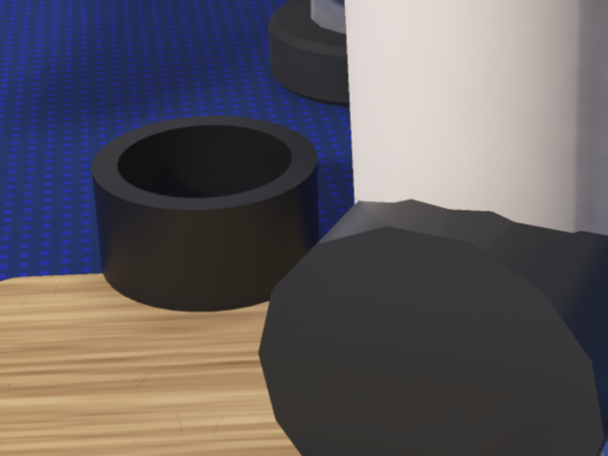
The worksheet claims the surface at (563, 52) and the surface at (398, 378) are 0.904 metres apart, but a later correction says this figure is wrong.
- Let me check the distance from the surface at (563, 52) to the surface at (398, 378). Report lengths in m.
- That's roughly 0.081 metres.
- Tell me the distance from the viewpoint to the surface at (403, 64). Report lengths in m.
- I'd estimate 0.31 metres.
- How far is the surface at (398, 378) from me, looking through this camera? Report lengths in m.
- Roughly 0.328 metres.
